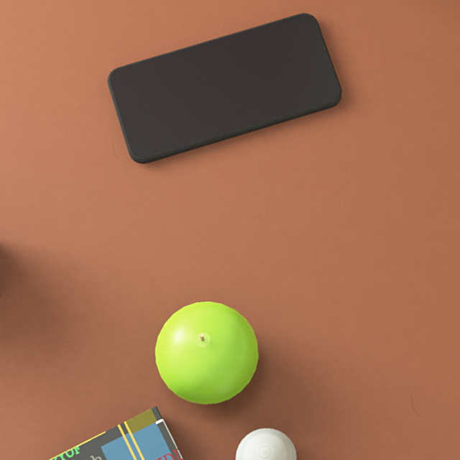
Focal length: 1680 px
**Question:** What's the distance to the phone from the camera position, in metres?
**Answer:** 1.2m

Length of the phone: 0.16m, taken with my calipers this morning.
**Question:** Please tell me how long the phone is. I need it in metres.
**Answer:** 0.16m

